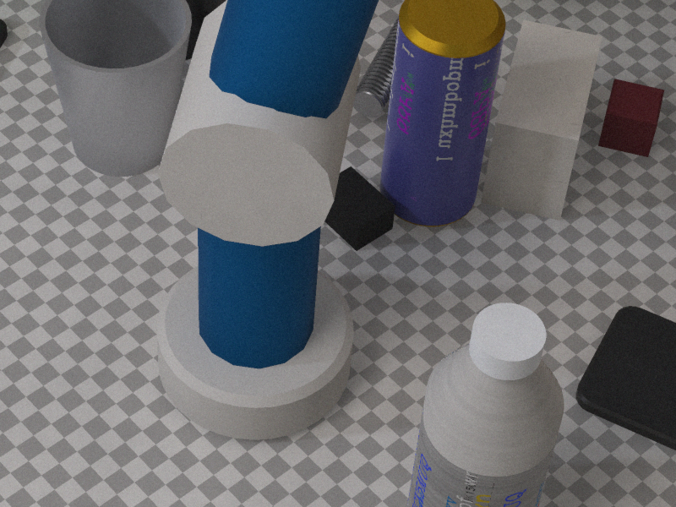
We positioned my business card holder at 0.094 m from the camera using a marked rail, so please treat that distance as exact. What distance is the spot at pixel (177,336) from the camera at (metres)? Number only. 0.847
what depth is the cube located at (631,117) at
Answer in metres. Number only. 0.971
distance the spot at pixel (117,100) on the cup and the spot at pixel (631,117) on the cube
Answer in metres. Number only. 0.285
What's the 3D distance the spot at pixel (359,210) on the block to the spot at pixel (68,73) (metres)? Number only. 0.168
